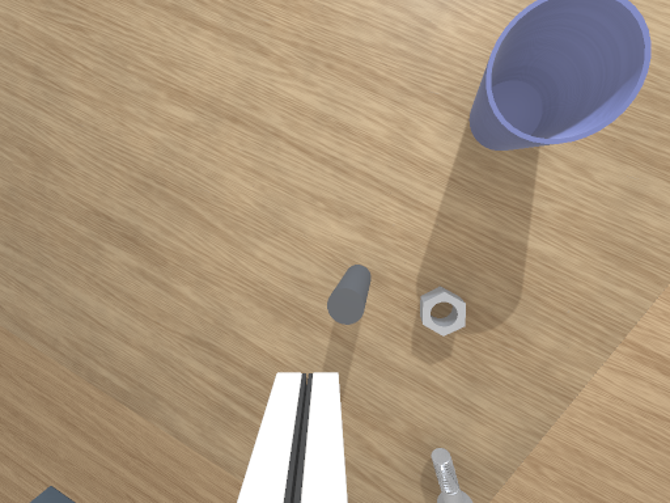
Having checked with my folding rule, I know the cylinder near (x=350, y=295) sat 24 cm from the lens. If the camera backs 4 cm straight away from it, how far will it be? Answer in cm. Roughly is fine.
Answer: 28 cm
